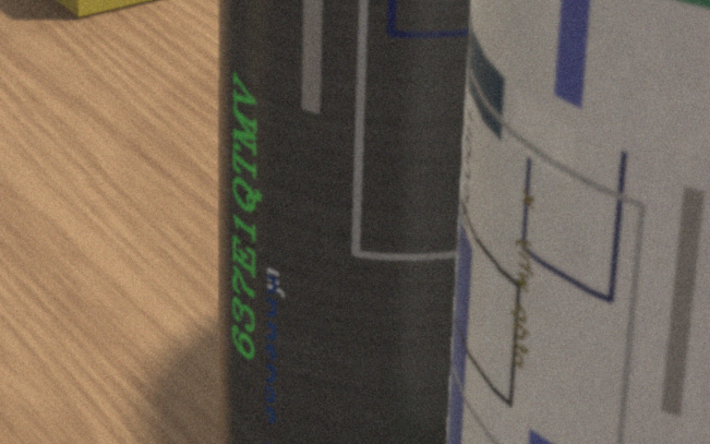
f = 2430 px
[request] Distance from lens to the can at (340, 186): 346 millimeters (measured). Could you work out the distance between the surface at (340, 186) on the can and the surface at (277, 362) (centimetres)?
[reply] The surface at (340, 186) on the can and the surface at (277, 362) are 3.5 cm apart.
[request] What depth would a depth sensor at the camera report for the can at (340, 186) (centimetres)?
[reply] The depth of the can at (340, 186) is 34.6 cm.
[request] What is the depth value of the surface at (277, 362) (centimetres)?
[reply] The surface at (277, 362) is at a depth of 36.6 cm.
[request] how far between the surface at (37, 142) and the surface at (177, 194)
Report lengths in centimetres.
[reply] Taking depth into account, the surface at (37, 142) and the surface at (177, 194) are 4.1 cm apart.
